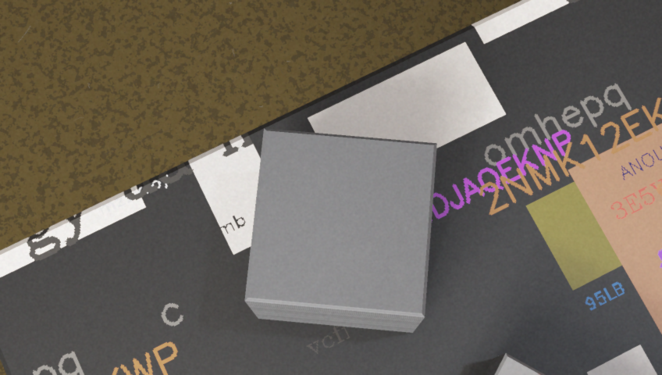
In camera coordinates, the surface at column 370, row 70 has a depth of 1096 millimetres.
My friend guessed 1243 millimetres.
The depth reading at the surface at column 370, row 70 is 1096 millimetres.
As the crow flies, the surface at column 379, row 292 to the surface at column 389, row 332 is 50 millimetres.
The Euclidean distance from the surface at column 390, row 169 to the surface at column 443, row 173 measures 55 millimetres.
